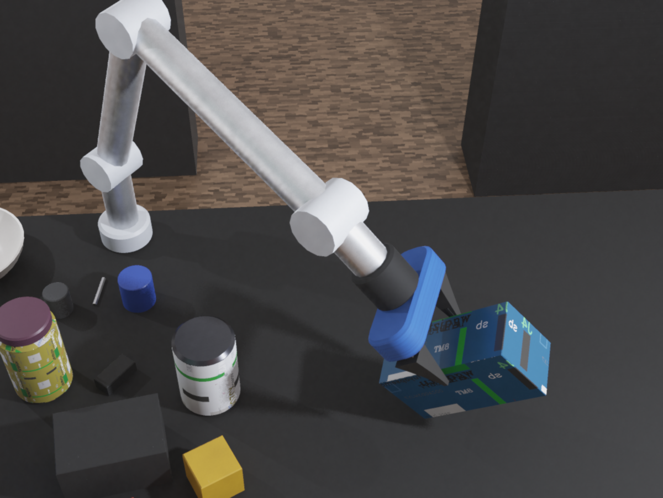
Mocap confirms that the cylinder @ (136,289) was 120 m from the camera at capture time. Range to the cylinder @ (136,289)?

That 120 m doesn't fit this picture. I'd estimate 121.2 centimetres.

